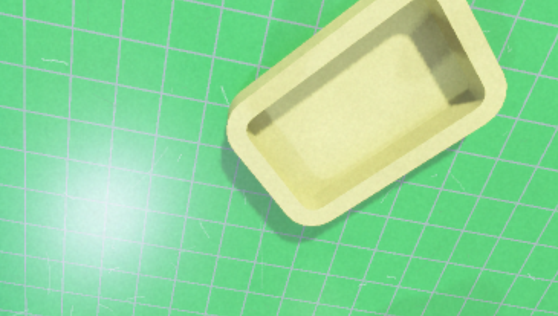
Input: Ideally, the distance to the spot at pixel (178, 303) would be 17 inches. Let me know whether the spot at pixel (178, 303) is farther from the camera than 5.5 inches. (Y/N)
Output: Y
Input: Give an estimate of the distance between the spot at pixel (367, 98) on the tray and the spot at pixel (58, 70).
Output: 4.8 inches
